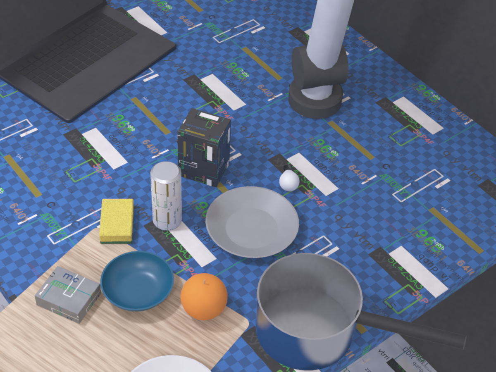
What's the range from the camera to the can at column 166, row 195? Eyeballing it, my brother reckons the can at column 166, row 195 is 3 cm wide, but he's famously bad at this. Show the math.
Real size ≈ 5.1 cm
Edge pixels: (152, 196), (181, 195)
Size in the image = √((181 - 152)² + (196 - 195)²) = 29 px
Focal length ≈ 900 px
Depth = focal length × real size / size in the image = 900 × 5.1 / 29 = 158.3 cm
